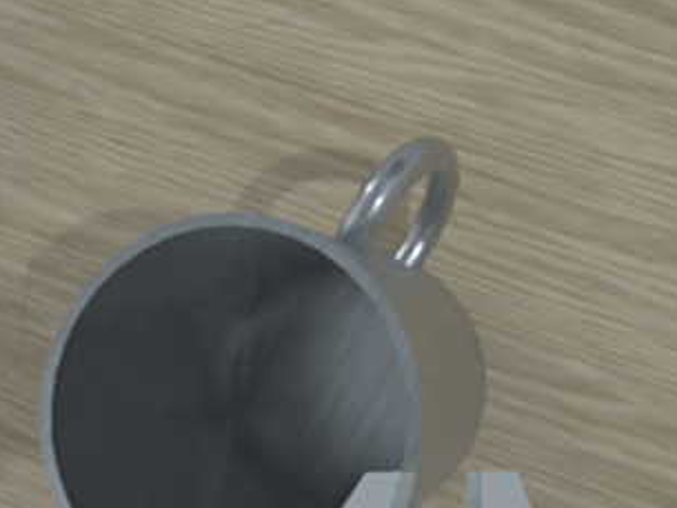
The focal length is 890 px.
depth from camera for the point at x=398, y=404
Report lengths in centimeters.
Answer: 29.9 cm
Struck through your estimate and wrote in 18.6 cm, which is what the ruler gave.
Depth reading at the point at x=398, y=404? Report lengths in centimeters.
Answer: 18.6 cm
